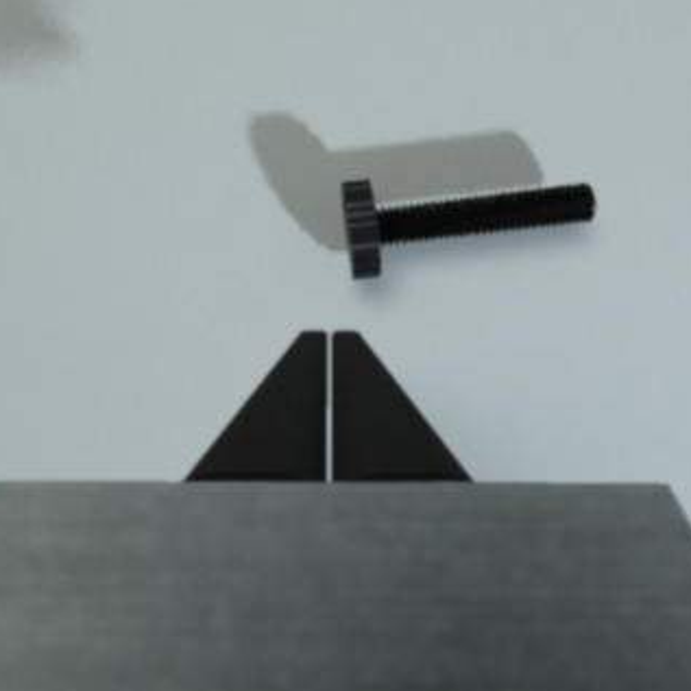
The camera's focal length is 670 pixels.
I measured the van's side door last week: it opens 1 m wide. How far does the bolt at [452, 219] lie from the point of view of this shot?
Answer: 0.187 m.
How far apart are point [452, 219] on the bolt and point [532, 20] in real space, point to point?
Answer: 0.074 m.
